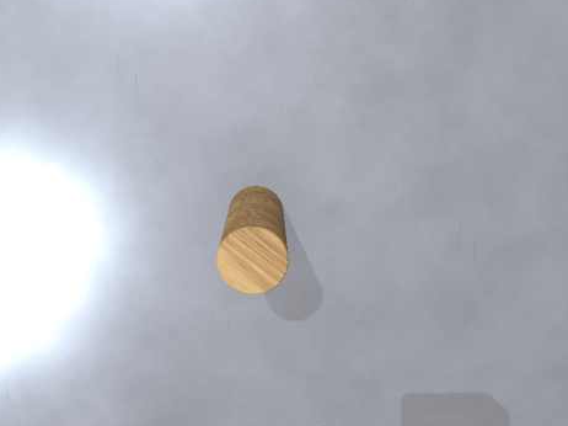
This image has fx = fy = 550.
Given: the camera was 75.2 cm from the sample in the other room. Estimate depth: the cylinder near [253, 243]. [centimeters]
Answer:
25 centimeters
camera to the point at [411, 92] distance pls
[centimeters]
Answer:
31.8 centimeters
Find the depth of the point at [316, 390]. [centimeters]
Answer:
36.7 centimeters
